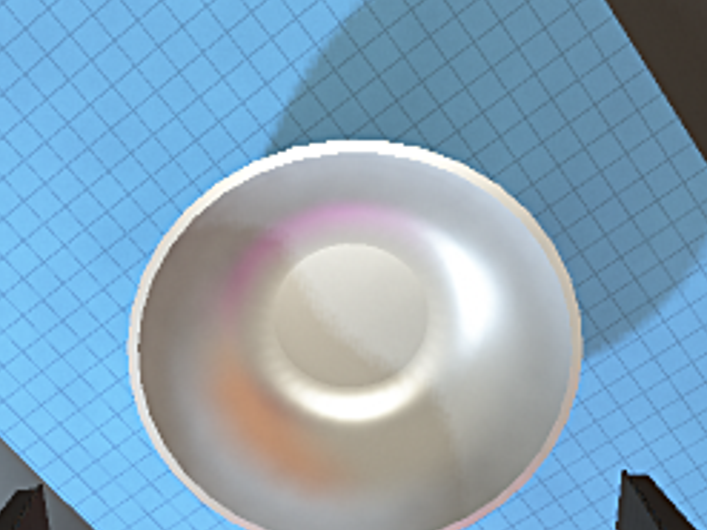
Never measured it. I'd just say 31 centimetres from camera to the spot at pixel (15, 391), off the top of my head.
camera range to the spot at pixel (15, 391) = 28 centimetres.
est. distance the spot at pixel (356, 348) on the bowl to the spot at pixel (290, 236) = 4 centimetres.
